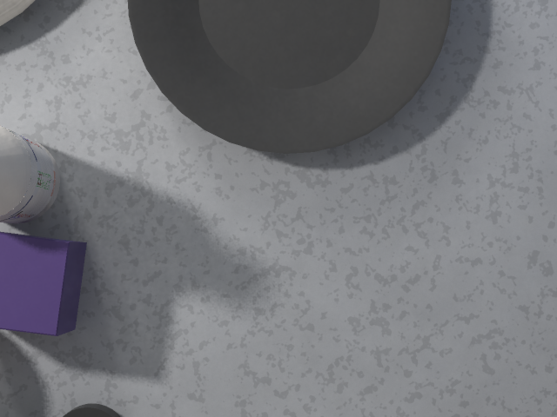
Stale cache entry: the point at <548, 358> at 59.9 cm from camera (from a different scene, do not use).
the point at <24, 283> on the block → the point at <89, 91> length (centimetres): 15
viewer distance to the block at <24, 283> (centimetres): 67.7
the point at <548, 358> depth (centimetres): 73.5
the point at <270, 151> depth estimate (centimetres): 71.8
